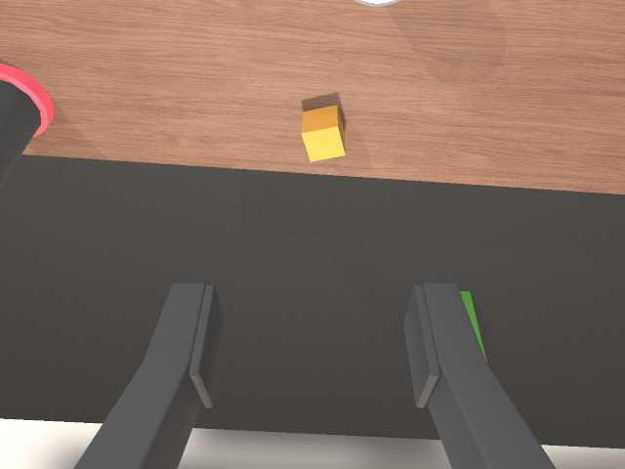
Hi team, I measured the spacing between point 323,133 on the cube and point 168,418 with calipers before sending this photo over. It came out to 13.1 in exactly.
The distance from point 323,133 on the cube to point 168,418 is 13.1 in.
